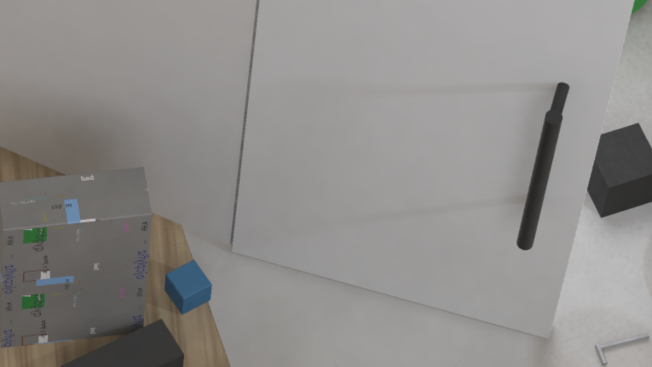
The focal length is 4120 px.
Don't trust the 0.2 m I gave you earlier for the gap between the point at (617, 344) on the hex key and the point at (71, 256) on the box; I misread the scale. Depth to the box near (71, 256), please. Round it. around 2.7 m
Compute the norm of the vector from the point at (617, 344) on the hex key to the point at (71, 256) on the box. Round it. around 0.4 m
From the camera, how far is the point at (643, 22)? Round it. around 2.9 m
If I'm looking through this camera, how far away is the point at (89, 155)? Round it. around 2.8 m
